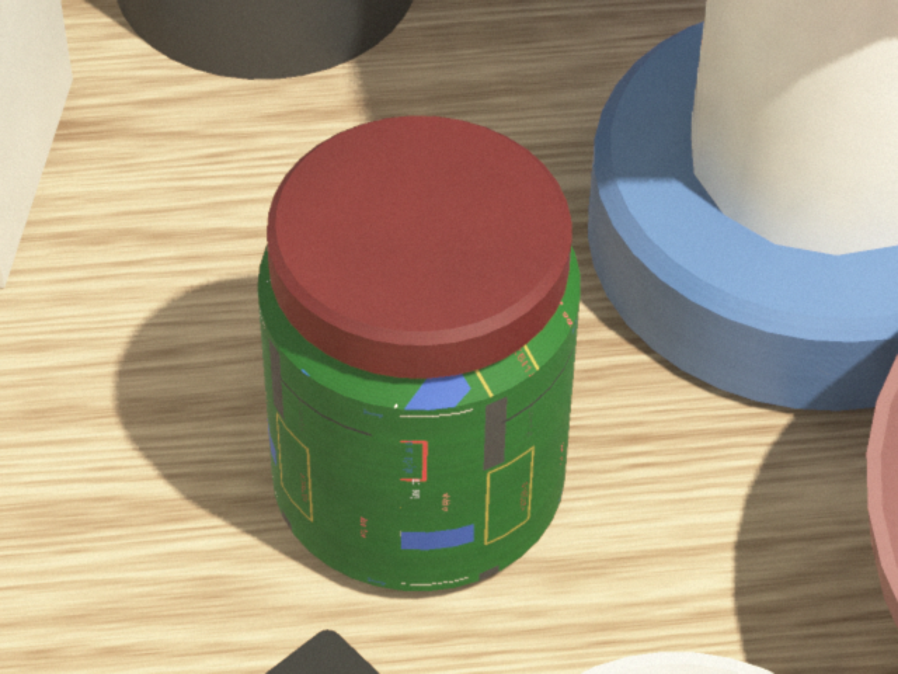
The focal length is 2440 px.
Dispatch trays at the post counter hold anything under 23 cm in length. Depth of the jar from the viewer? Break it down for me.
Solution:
Actual size: about 6.8 cm
Edge pixels: (263, 353), (574, 353)
Apparent size = 574 - 263 = 311 px
Depth = focal length * actual size / apparent size = 2440 * 6.8 / 311 = 53.4 cm
